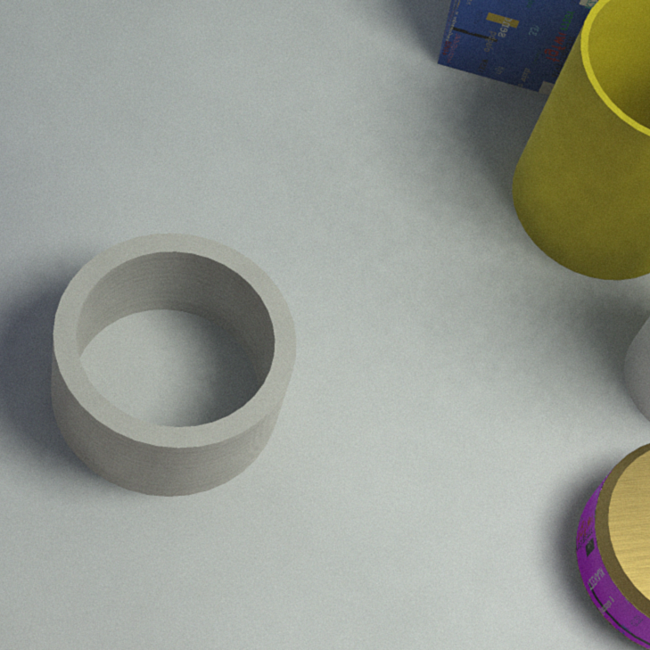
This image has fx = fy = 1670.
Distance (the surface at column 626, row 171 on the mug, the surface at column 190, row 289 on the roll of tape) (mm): 185
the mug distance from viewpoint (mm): 679
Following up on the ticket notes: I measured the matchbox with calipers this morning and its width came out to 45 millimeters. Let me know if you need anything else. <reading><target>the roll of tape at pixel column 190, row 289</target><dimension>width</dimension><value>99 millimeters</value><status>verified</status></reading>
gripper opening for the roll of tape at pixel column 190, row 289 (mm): 99
